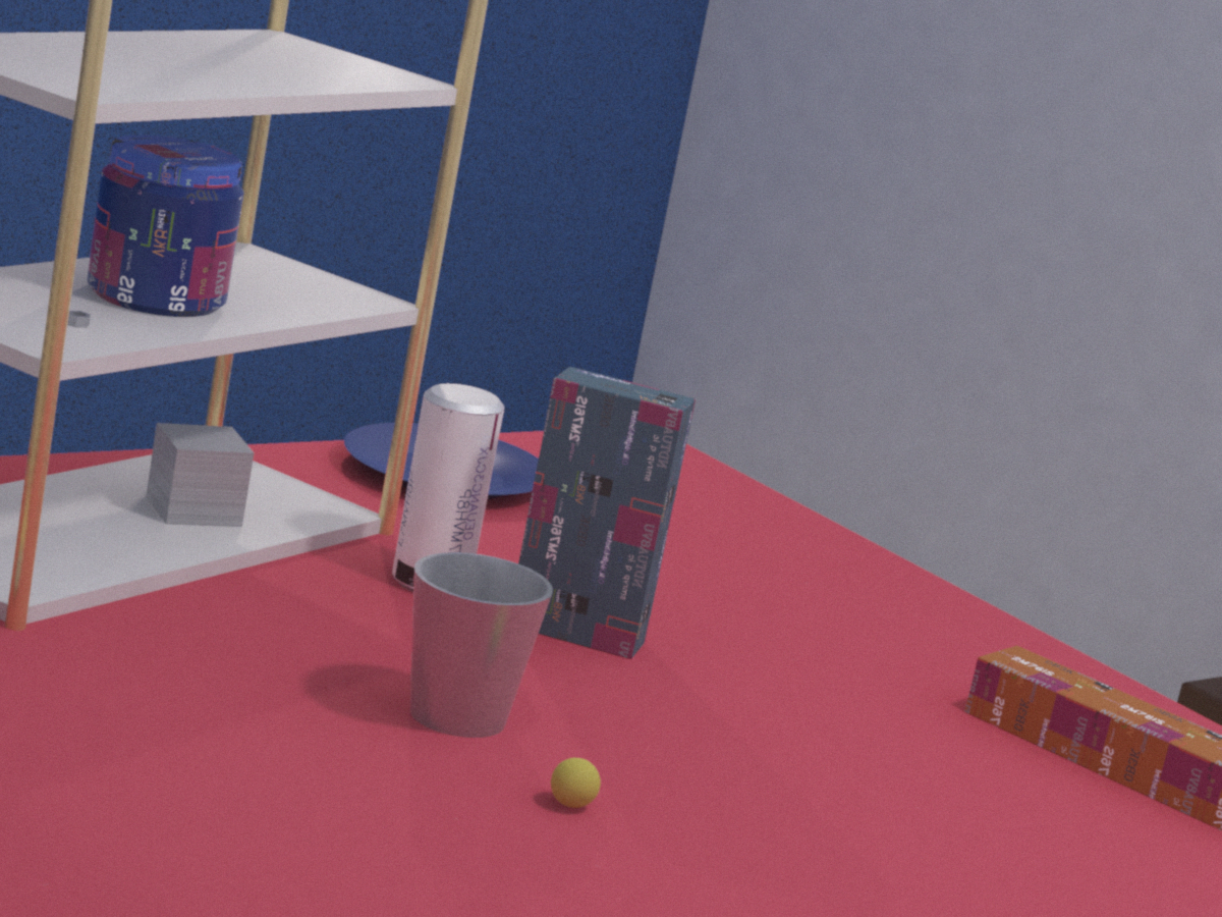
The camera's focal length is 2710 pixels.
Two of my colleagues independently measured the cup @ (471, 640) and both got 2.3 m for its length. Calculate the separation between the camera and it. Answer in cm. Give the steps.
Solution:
2.3 m can't be right, so I'll go by the picture.
Physical size: about 11.1 cm
Opposite edges: (474, 736), (485, 555)
Size in the image = sqrt((485 - 474)^2 + (736 - 555)^2) = 181 px
Distance from the camera = focal length * physical size / size in the image = 2710 * 11.1 / 181 = 166.2 cm
